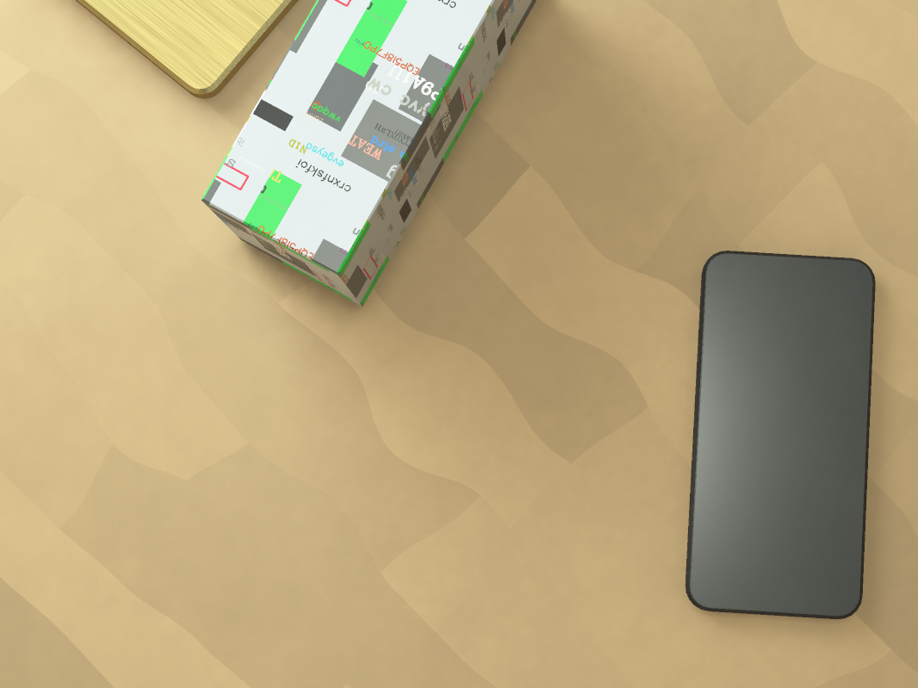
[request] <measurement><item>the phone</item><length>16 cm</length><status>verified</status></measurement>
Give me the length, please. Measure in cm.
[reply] 16 cm.
